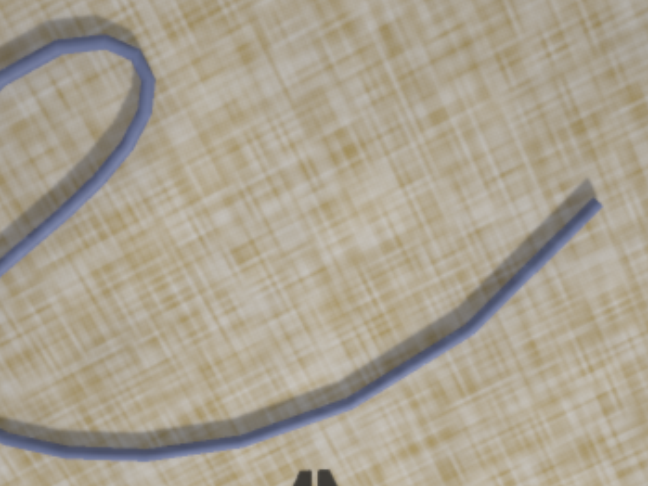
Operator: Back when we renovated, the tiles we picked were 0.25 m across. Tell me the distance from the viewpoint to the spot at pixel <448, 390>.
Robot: 0.238 m
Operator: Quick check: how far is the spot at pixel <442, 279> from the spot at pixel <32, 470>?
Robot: 0.157 m
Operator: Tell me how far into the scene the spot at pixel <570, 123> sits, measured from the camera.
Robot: 0.227 m
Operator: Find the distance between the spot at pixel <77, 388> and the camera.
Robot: 0.234 m
